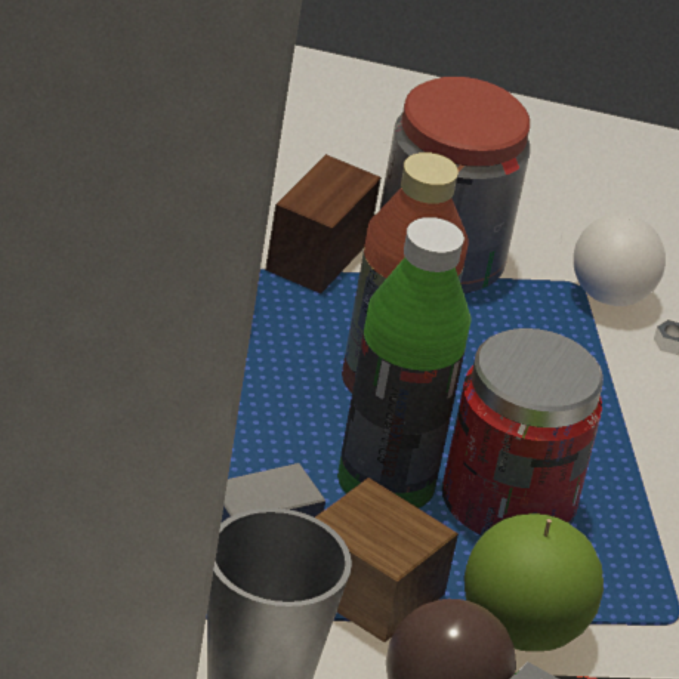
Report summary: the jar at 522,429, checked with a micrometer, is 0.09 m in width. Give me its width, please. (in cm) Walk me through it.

Real size ≈ 9.0 cm (given)
Answer: 9.0 cm
